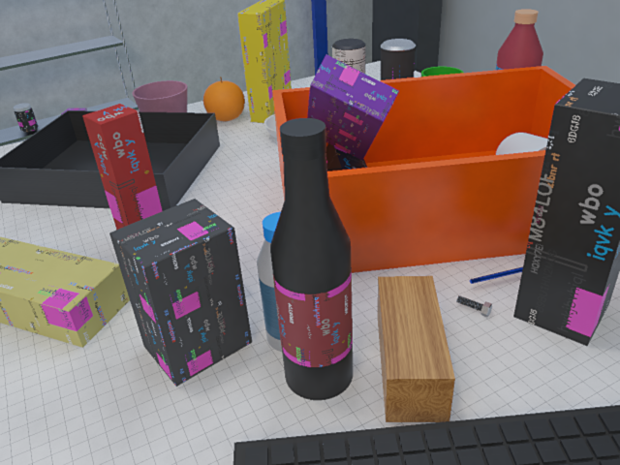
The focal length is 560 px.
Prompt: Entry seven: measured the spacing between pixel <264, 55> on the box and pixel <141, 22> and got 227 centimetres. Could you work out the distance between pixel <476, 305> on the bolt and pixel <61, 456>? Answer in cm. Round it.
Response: 39

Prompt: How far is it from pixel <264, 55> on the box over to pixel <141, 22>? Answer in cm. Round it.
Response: 227

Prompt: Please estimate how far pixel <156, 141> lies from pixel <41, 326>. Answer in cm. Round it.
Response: 46

